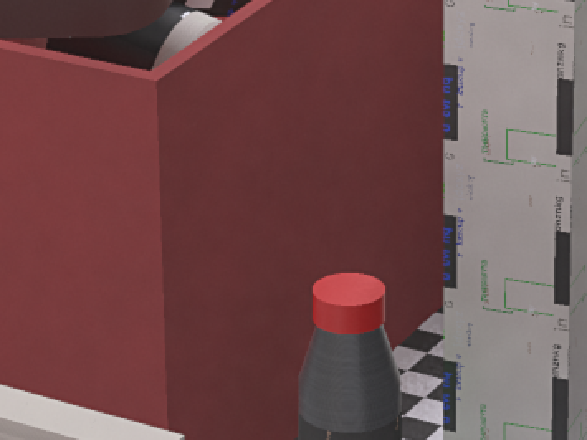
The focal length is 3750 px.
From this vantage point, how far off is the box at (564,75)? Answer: 158 centimeters
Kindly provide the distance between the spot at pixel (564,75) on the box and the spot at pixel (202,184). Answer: 16 centimeters
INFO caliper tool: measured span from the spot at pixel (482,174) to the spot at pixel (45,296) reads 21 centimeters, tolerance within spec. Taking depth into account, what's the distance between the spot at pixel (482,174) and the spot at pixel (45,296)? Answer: 21 centimeters
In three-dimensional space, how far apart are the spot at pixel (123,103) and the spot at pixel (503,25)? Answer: 18 centimeters
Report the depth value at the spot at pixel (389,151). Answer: 186 centimeters
